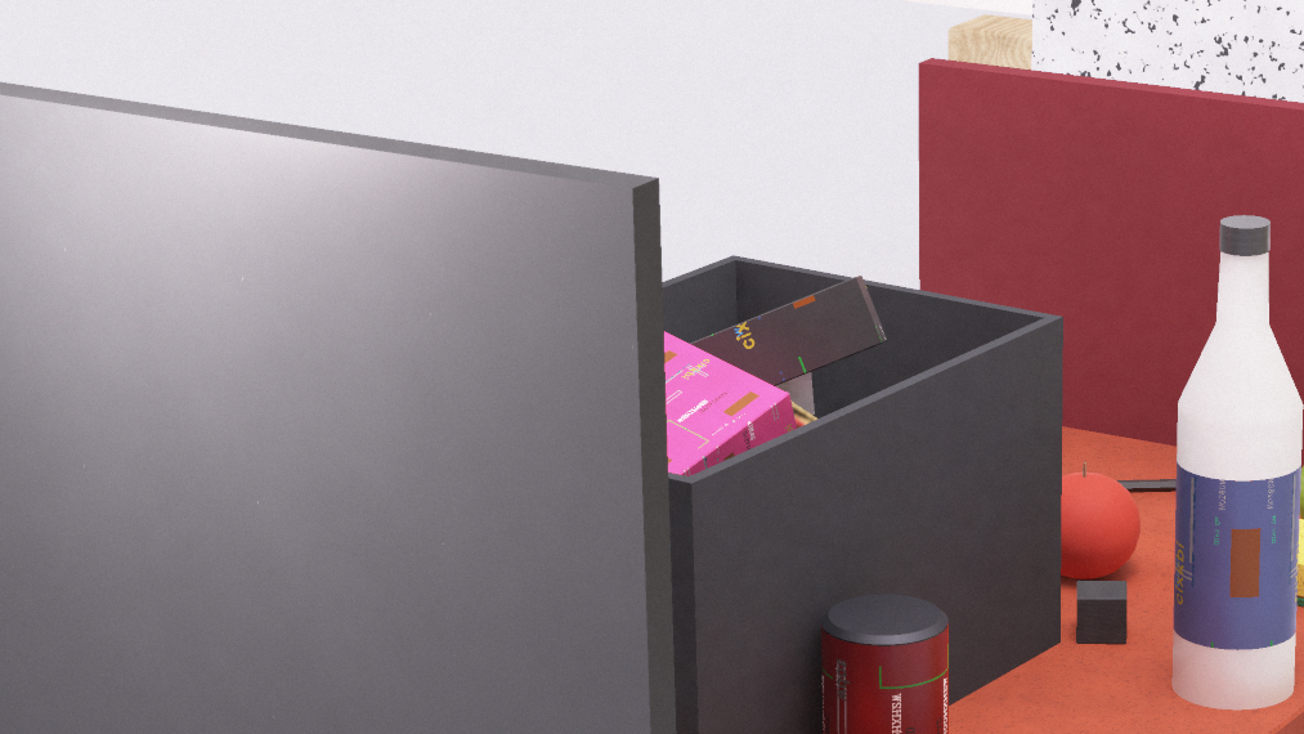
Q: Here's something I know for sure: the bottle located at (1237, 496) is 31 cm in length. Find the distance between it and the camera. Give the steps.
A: Real size = 31.0 cm, as given
Endpoints: (1233, 709), (1244, 216)
Apparent size = √((1244 − 1233)² + (709 − 216)²) = 493 px
Focal length ≈ 3740 px
Distance = focal length × real size / apparent size = 3740 × 31.0 / 493 = 235.2 cm
